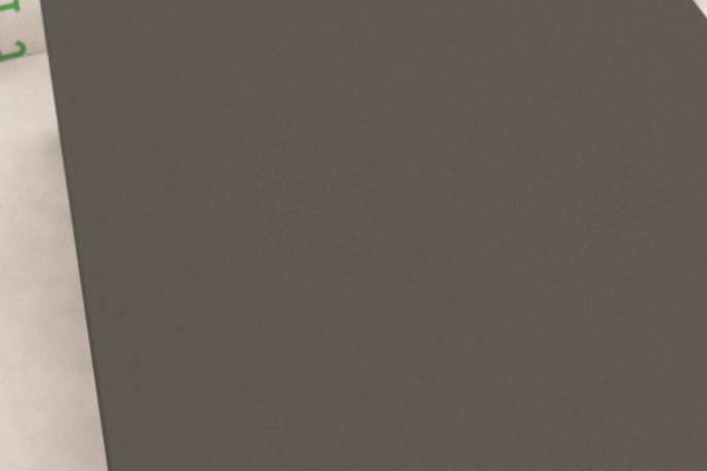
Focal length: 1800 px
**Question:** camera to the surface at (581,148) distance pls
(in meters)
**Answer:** 0.371m

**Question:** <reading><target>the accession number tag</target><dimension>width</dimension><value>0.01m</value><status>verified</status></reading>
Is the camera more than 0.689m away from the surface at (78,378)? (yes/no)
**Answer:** No

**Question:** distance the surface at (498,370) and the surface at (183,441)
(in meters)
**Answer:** 0.056m

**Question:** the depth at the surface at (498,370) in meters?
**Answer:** 0.314m

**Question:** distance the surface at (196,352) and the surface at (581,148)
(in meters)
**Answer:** 0.098m

